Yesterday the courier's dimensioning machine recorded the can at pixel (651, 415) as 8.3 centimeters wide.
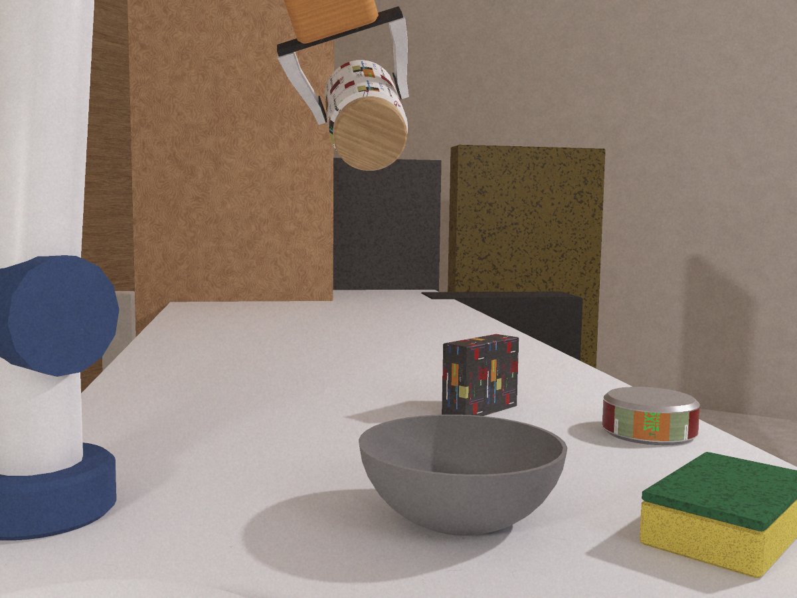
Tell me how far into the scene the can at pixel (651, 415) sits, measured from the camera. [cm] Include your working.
Real size = 8.3 cm (given)
Endpoints: (602, 413), (699, 418)
Size in pixels = √((699 - 602)² + (418 - 413)²) = 97 px
Focal length ≈ 790 px
Distance from the camera = focal length · real size / size in pixels = 790 · 8.3 / 97 = 67.6 cm
